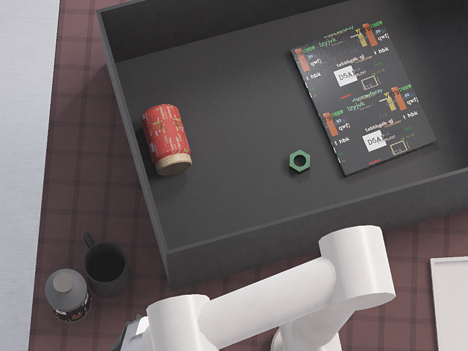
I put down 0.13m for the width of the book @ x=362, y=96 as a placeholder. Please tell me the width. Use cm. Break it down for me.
Depth ≈ 287.0 cm
Opposite edges: (317, 116), (407, 76)
Apparent span = √((407 - 317)² + (116 - 76)²) = 98 px
Focal length ≈ 1780 px
Real span = depth × apparent span / focal length = 287.0 × 98 / 1780 = 15.8 cm
